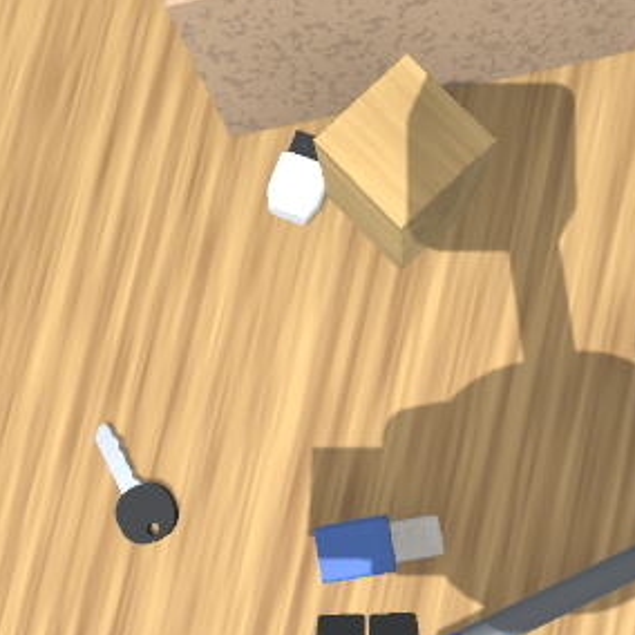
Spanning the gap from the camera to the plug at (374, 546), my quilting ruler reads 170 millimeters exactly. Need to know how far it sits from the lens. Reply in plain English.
The stated value is 170 millimeters.
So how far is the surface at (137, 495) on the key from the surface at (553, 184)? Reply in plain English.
Straight line: 173 millimeters.
